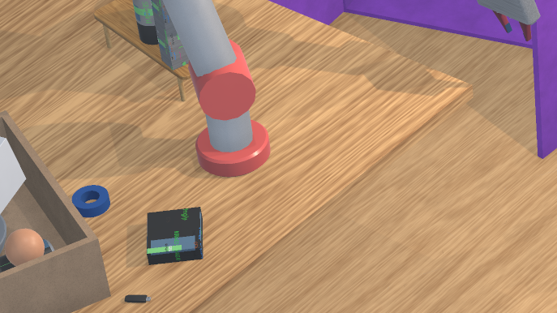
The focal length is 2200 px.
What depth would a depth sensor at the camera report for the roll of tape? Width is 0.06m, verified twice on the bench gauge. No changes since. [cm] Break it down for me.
Actual span = 6.0 cm (as stated)
Opposite edges: (75, 206), (107, 195)
Span in pixels = √((107 - 75)² + (206 - 195)²) = 34 px
Distance = focal length × actual span / span in pixels = 2200 × 6.0 / 34 = 388.2 cm
